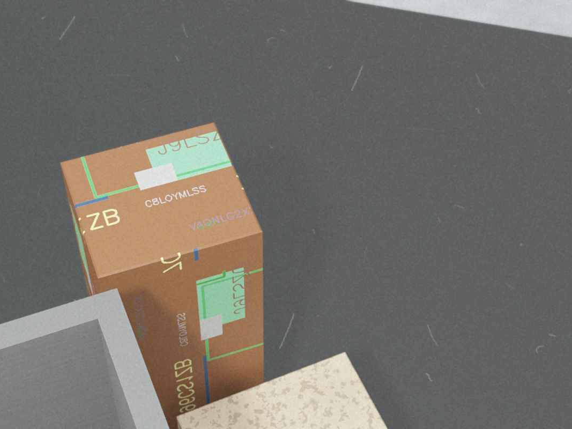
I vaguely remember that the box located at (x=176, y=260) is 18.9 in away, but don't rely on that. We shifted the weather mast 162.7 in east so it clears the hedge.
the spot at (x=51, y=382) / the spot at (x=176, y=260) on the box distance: 2.8 in
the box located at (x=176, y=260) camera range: 19.7 in
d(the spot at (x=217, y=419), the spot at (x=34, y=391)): 5.1 in
